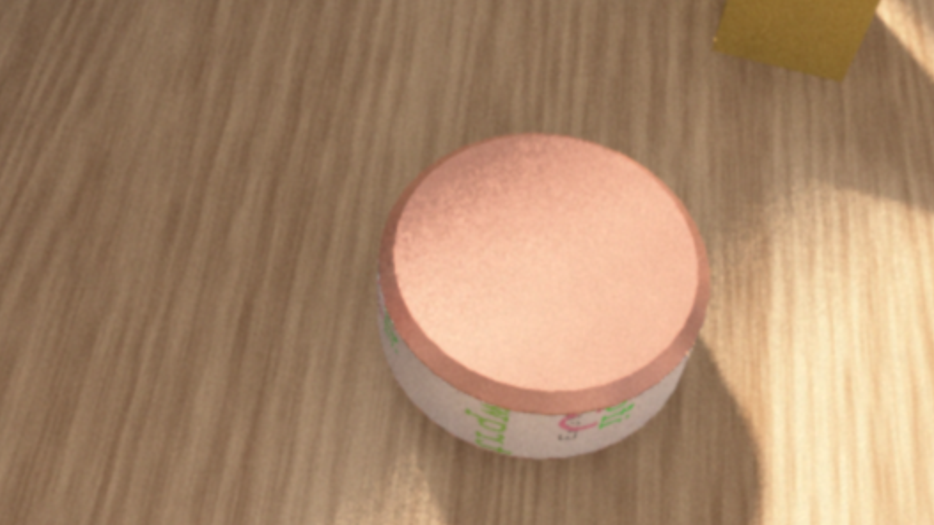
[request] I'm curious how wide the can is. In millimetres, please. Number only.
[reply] 83
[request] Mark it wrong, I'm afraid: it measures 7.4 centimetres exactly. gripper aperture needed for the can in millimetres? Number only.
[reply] 74
